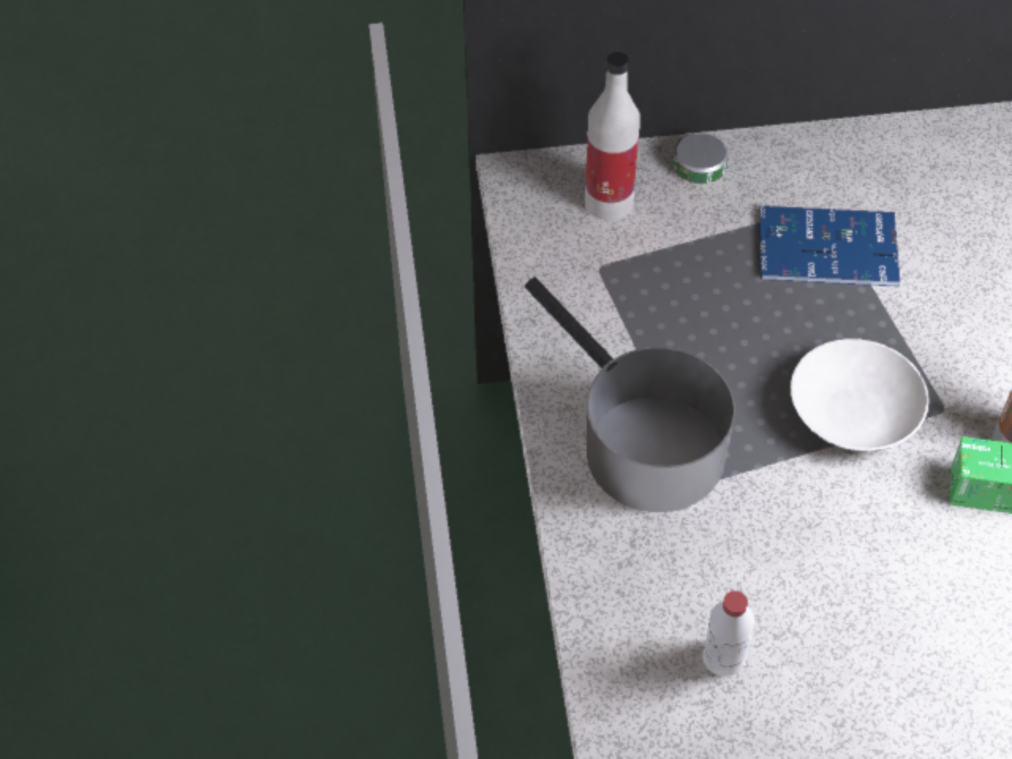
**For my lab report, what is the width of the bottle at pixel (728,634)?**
0.05 m.

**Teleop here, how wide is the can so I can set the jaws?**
0.08 m.

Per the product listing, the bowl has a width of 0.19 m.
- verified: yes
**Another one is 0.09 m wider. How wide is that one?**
0.28 m.

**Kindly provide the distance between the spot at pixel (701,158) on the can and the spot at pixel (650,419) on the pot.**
0.5 m.

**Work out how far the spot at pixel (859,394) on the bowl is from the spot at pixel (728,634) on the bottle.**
0.51 m.

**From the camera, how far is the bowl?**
2.46 m.

